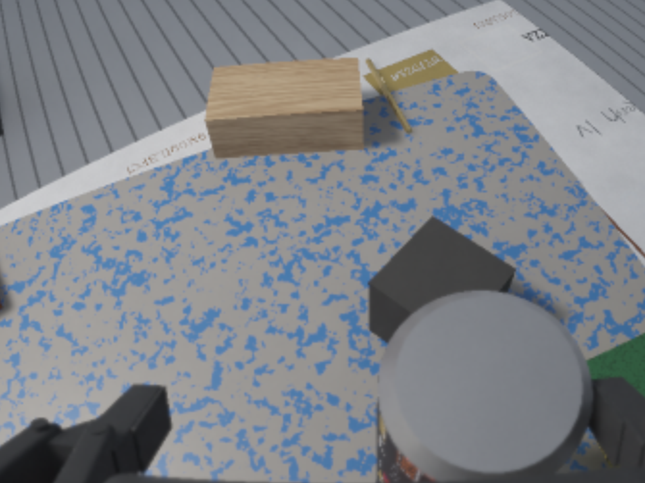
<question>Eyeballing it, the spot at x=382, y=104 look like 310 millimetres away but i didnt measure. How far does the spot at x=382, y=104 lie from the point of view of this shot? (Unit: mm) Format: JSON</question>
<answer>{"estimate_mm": 382}</answer>
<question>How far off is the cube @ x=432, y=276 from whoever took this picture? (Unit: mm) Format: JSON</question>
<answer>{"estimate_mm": 255}</answer>
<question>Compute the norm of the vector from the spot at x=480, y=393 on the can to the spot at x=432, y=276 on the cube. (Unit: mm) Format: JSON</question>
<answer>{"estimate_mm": 123}</answer>
